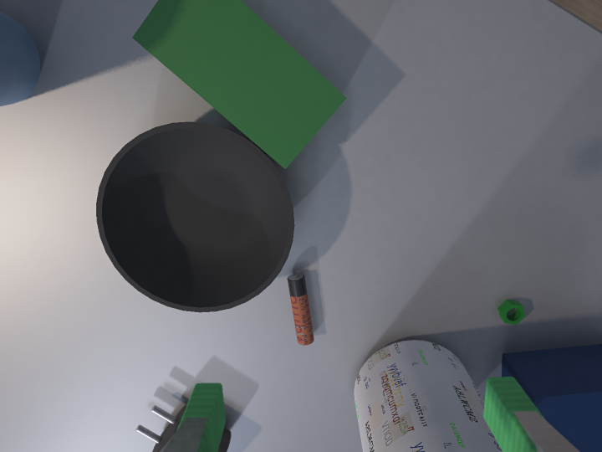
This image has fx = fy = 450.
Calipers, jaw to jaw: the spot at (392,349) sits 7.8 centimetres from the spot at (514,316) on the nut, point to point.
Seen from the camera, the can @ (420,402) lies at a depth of 22.6 centimetres.
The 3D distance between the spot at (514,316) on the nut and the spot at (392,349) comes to 7.8 centimetres.
